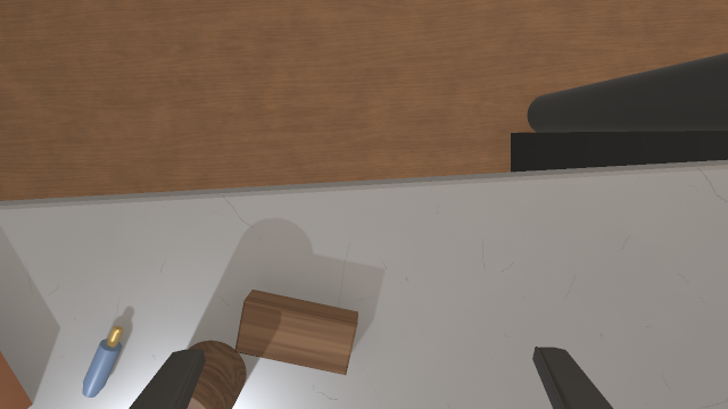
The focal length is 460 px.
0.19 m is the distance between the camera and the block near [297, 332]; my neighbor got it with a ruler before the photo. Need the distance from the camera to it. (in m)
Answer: 0.19
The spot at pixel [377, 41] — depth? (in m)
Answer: 0.837
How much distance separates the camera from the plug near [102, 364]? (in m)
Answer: 0.201
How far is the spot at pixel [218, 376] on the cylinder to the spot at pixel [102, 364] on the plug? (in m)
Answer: 0.057
